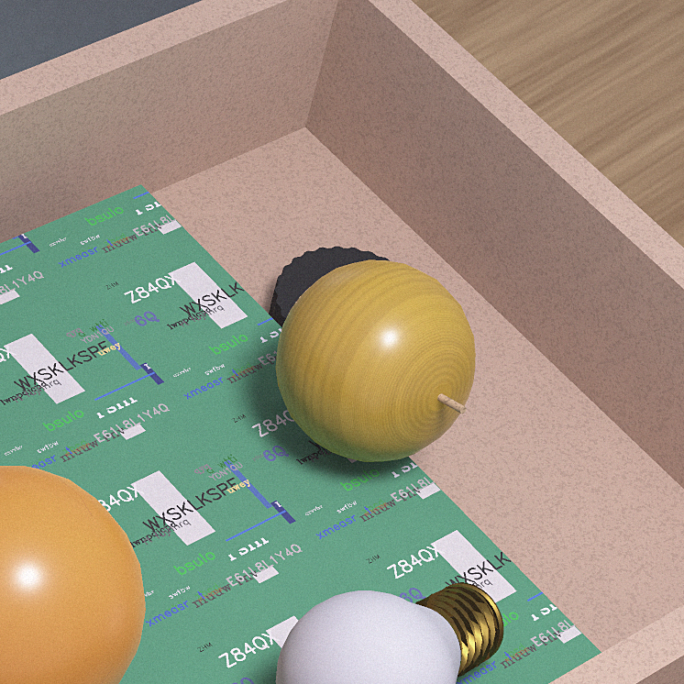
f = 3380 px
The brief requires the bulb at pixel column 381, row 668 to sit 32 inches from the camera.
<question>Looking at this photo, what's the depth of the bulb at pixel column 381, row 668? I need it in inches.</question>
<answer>38 inches</answer>
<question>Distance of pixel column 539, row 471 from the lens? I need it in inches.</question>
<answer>45 inches</answer>
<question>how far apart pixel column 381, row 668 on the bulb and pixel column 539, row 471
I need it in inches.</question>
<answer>8 inches</answer>
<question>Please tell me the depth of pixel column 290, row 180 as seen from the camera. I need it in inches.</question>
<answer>48 inches</answer>
